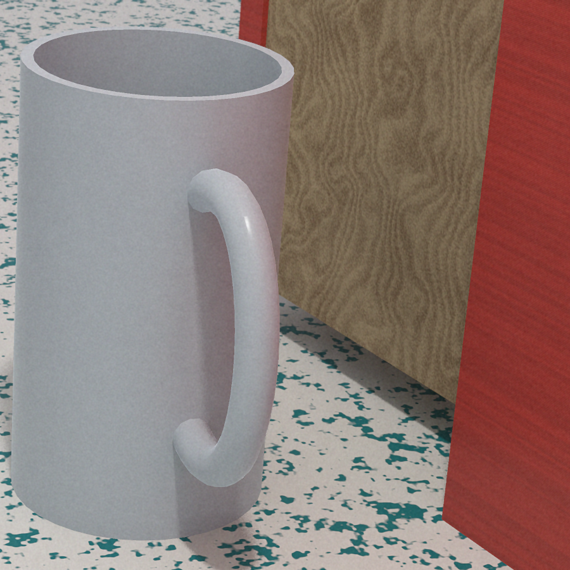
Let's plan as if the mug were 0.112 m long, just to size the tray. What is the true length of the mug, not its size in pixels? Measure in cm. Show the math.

Distance ~ 47.1 cm
Edge pixels: (143, 539), (158, 27)
Apparent size = sqrt((158 - 143)**2 + (539 - 27)**2) = 512 px
Focal length ~ 1870 px
Real size = distance * apparent size / focal length = 47.1 * 512 / 1870 = 12.9 cm
